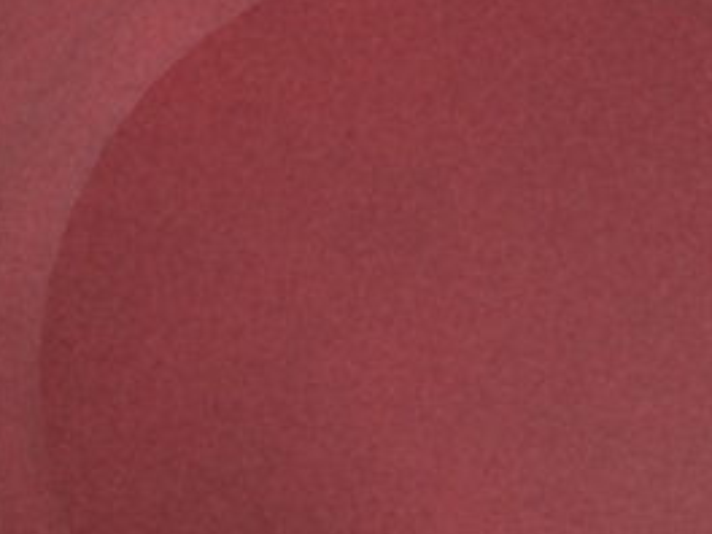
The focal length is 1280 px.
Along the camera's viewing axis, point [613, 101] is 18cm out.
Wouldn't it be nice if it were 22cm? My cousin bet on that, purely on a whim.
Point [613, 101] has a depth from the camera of 18cm.
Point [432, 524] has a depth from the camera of 17.5cm.
